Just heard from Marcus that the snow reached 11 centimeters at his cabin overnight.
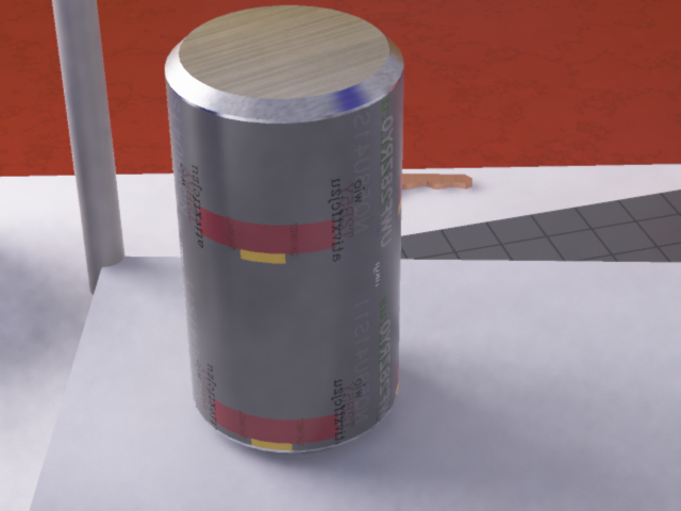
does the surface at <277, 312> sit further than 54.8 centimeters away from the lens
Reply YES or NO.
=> NO
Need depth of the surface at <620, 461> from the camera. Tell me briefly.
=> Looks like 43.7 centimeters.
